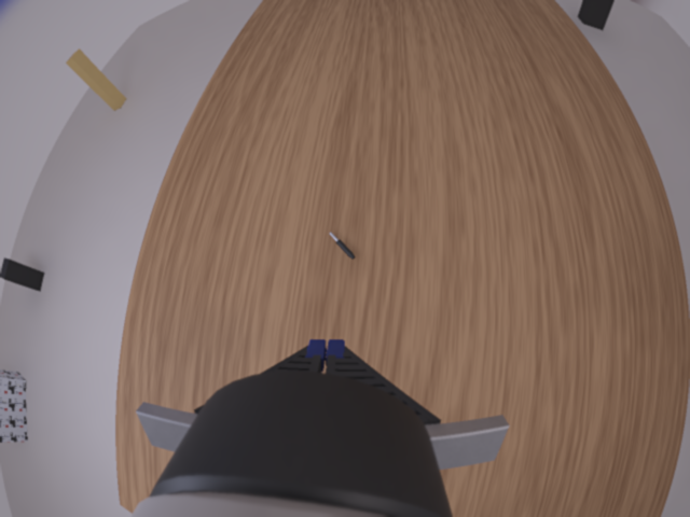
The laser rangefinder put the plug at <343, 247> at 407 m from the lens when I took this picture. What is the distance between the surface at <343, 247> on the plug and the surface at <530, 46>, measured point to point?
Around 668 millimetres
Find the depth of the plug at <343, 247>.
About 407 millimetres, going by the photo. Is 407 m a typo?
